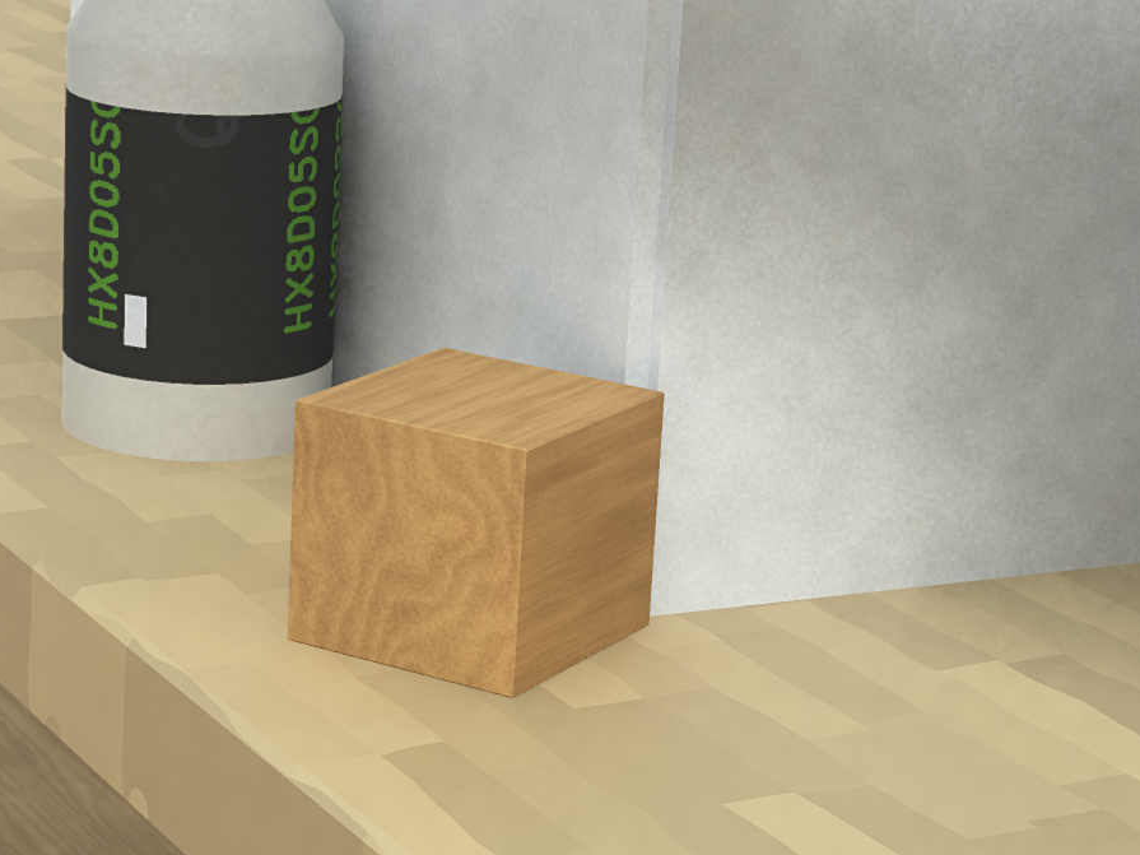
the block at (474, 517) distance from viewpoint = 20 inches
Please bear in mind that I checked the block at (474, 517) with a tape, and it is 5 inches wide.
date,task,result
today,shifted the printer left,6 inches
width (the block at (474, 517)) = 5 inches
